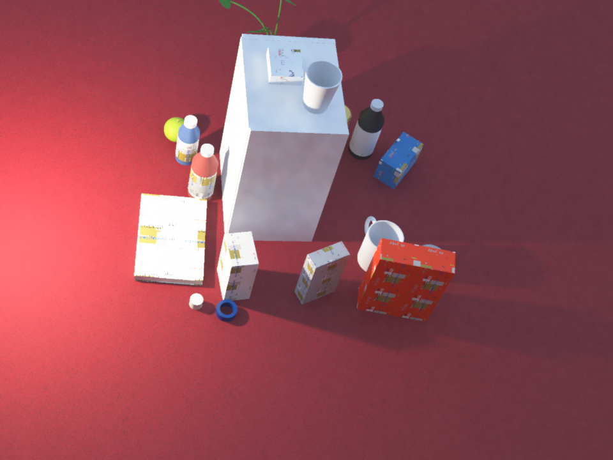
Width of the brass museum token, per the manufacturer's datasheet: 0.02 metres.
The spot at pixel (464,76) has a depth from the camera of 2.8 metres.
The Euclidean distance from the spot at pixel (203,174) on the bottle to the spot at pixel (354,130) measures 0.4 metres.
